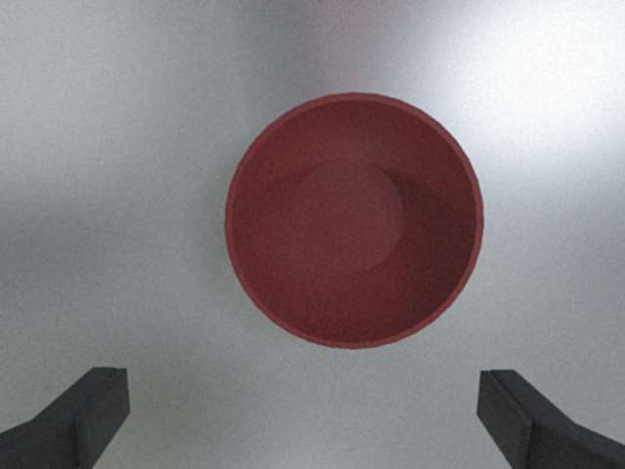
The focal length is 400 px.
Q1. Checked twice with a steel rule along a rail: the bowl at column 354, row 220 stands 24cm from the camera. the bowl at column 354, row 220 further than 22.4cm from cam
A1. yes

